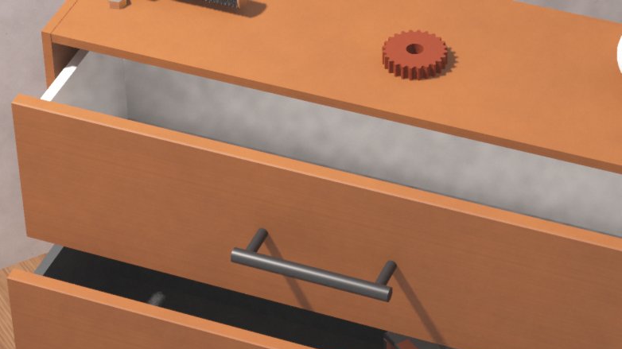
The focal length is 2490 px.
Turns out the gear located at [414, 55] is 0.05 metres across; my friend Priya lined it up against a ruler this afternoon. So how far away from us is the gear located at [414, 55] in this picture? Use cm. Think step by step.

Real size = 5.0 cm (given)
Edges: (382, 55), (447, 55)
Apparent size = 447 - 382 = 65 px
Distance from the camera = focal length * real size / apparent size = 2490 * 5.0 / 65 = 191.5 cm
